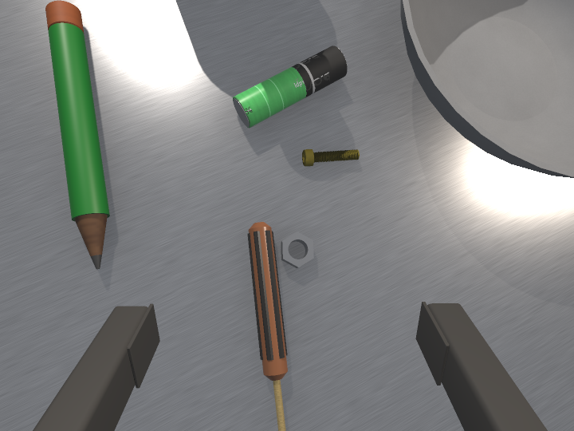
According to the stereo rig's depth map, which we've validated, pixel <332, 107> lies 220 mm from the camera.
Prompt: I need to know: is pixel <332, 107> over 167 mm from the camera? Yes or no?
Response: Yes.

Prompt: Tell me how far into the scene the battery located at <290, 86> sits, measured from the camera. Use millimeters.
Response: 200

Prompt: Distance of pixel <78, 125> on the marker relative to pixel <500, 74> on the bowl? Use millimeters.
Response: 244

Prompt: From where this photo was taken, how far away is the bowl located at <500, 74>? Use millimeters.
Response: 233

